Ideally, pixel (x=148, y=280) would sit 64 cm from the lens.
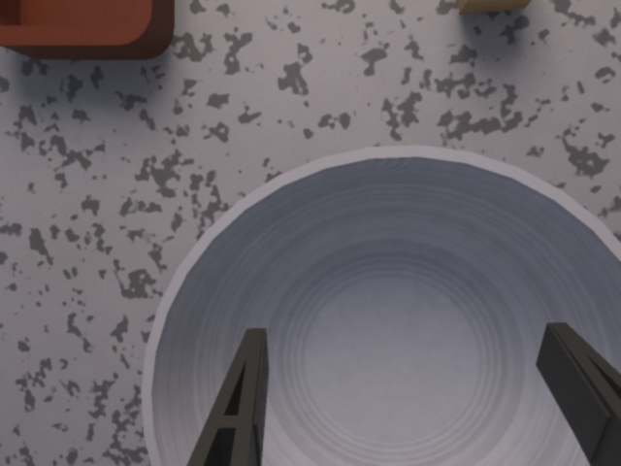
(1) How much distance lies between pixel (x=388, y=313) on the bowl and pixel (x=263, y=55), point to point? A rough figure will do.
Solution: 10 cm
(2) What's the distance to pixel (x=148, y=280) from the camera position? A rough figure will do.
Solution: 19 cm
